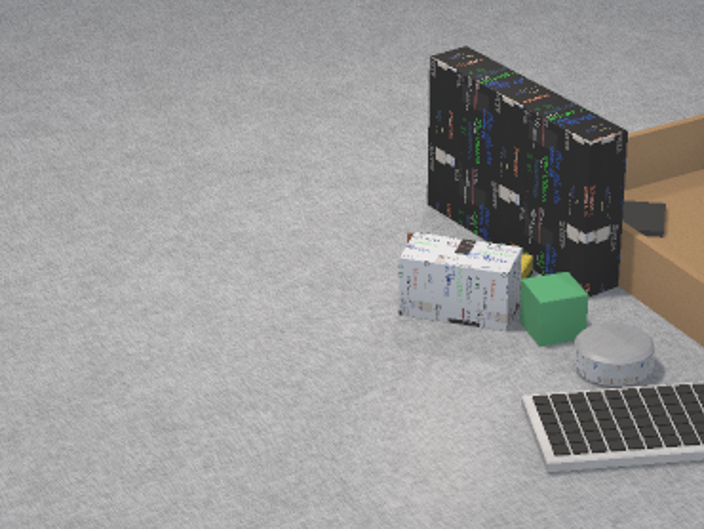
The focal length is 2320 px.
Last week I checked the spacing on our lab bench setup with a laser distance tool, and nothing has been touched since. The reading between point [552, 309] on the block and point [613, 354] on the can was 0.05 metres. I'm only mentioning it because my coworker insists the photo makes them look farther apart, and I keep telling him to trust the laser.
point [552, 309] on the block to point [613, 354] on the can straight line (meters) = 0.05
